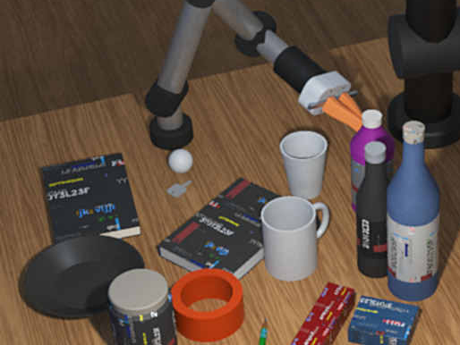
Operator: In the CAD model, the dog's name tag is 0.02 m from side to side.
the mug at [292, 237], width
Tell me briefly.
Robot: I'd say 0.08 m.
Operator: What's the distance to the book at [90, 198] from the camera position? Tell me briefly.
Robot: Roughly 2.35 m.
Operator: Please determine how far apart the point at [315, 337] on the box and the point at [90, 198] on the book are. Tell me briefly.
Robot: Around 0.49 m, point to point.
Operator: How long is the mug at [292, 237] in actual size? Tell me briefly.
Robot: It's about 0.13 m long.
